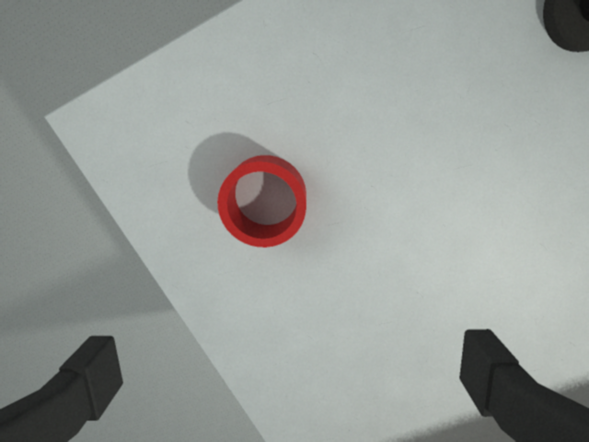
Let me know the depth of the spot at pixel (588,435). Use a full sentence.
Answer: The range from the camera to the spot at pixel (588,435) is 0.069 m.
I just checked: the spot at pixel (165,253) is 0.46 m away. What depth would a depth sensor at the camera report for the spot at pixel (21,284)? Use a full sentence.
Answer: The distance from the camera to the spot at pixel (21,284) is 1.481 m.
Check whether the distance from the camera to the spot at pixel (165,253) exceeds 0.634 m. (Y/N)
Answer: N
